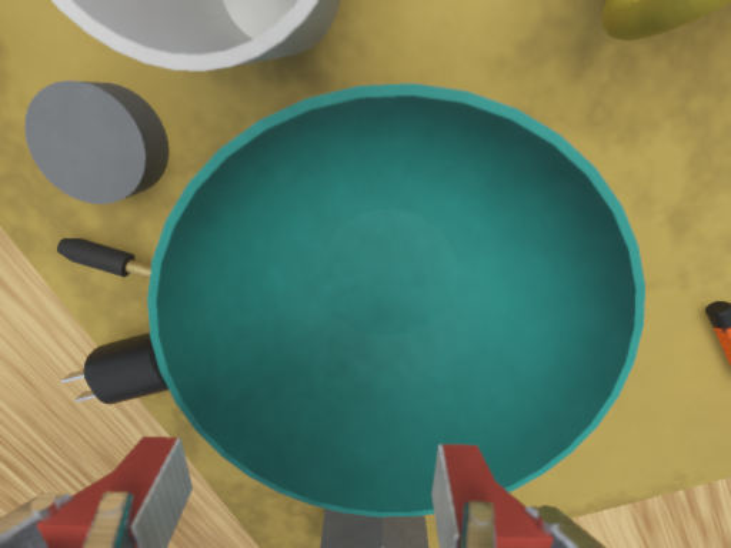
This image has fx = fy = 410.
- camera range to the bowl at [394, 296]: 0.209m
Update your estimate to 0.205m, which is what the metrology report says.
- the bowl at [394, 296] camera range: 0.205m
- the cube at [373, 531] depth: 0.228m
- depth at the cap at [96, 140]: 0.163m
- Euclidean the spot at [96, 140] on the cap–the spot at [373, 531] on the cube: 0.232m
